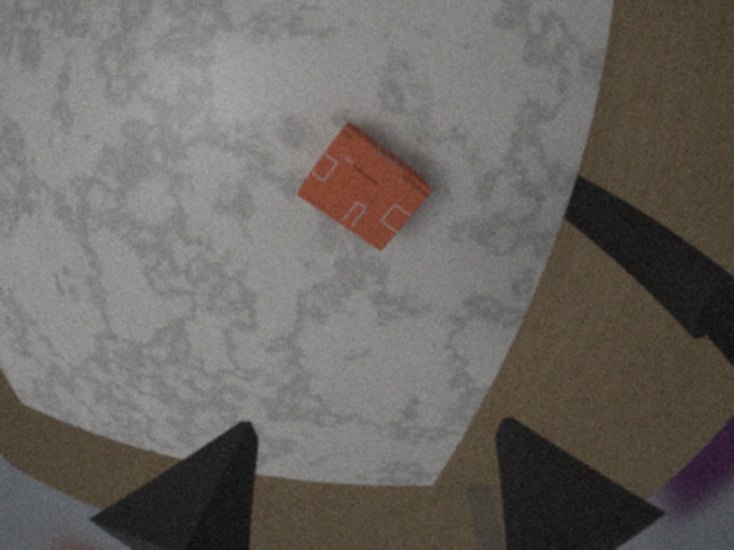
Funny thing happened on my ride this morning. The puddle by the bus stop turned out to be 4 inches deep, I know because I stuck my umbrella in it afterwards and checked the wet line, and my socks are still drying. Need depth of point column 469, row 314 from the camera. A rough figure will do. 11 inches
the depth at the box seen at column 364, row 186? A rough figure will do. 8 inches
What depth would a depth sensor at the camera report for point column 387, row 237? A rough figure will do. 8 inches
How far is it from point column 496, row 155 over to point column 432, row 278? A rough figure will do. 4 inches
